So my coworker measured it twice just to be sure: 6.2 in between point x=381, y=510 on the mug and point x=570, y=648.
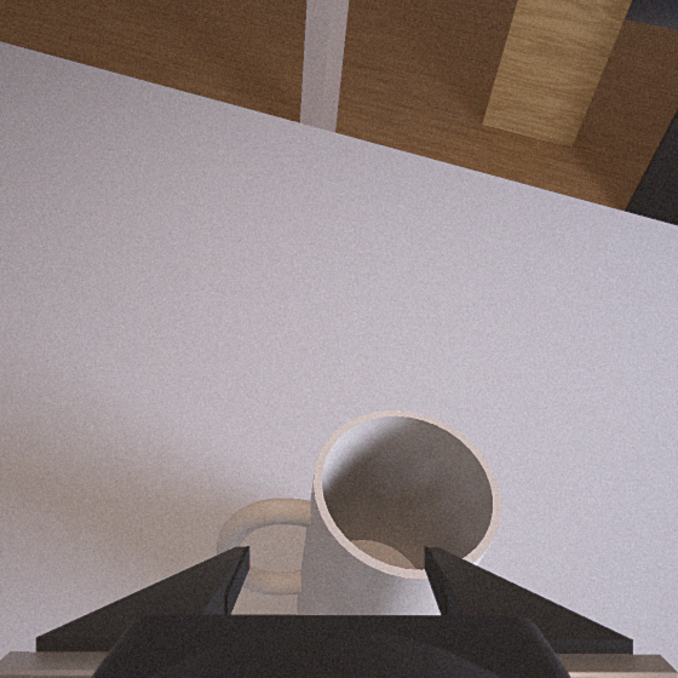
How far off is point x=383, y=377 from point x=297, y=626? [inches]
10.1 in
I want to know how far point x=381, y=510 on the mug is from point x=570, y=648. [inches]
6.2 in
